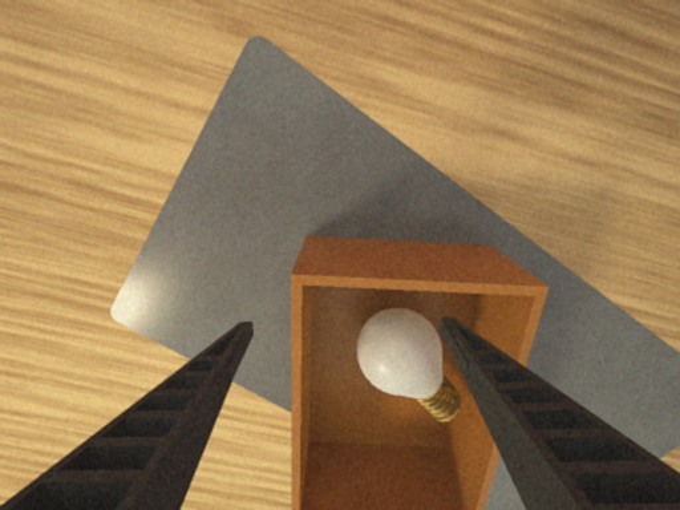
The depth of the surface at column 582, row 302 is 23.5 cm.
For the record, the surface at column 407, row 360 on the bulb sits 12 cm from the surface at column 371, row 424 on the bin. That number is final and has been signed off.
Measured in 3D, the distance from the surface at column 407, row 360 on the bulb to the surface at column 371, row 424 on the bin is 12 cm.
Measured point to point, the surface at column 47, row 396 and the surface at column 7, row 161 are 19.4 cm apart.
